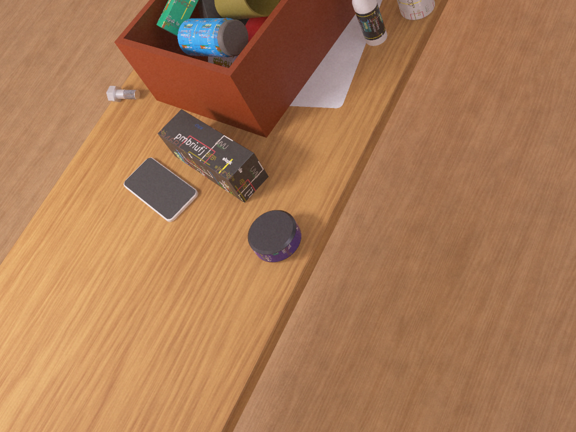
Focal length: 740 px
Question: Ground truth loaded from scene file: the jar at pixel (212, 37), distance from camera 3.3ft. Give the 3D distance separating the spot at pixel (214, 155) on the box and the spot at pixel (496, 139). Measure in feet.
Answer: 3ft

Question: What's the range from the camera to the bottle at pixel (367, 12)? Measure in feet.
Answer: 3.4ft

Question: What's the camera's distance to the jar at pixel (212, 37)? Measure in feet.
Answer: 3.3ft

